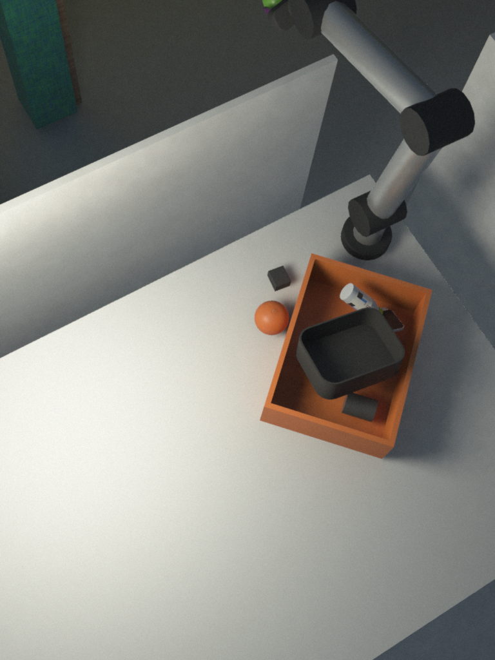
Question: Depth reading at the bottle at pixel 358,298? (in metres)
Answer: 2.02 metres.

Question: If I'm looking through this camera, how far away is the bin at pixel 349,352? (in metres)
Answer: 2 metres.

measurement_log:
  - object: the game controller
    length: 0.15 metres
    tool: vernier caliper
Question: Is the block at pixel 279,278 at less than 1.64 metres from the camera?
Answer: No.

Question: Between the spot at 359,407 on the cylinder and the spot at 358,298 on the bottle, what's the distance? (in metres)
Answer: 0.25 metres.

